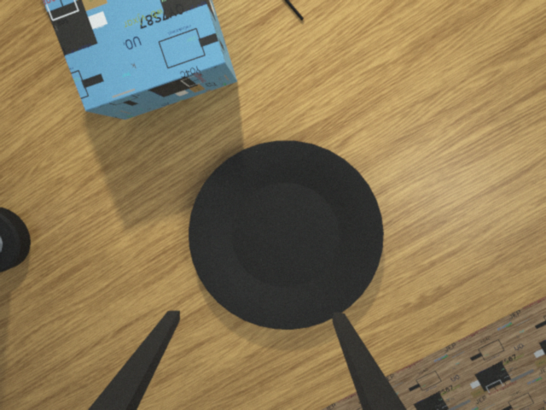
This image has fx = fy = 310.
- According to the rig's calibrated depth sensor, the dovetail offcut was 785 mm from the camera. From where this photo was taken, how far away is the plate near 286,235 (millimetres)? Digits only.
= 410
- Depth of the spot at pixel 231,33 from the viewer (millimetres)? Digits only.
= 376
